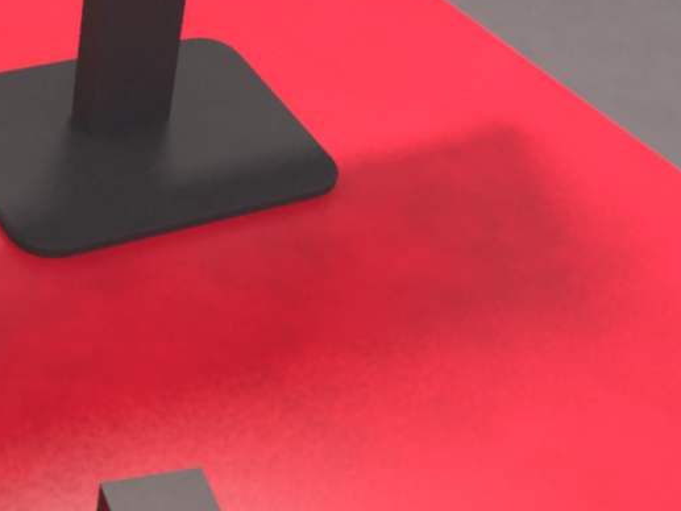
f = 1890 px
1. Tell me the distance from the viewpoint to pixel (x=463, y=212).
120 cm.
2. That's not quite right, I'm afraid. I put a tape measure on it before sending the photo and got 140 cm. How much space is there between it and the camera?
140 cm.
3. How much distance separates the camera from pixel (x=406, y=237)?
136.5 cm.
